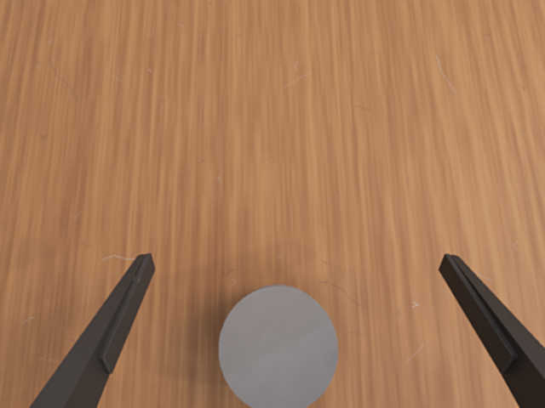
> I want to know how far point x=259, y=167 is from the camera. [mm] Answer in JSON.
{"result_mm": 157}
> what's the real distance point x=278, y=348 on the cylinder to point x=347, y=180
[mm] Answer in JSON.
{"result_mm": 81}
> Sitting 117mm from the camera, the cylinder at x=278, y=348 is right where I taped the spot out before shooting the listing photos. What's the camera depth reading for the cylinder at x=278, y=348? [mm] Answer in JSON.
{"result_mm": 117}
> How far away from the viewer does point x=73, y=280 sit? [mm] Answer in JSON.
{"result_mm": 144}
